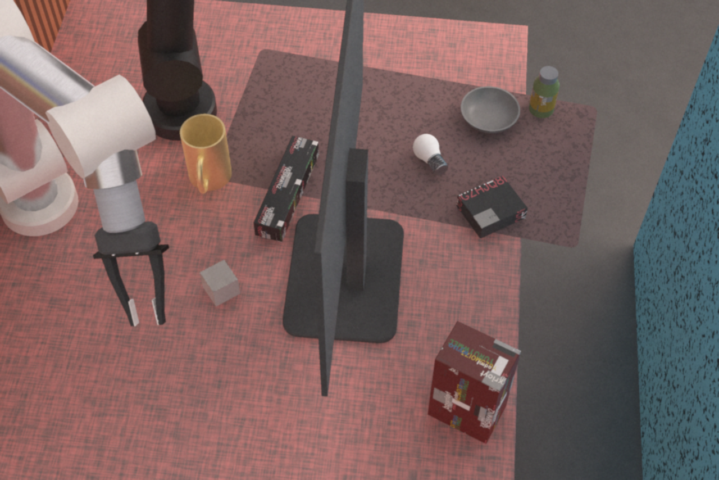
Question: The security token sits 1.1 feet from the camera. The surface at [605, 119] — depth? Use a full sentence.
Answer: The camera depth at the surface at [605, 119] is 8.9 feet.

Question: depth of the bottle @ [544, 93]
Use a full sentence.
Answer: The z-distance from the camera to the bottle @ [544, 93] is 5.8 feet.

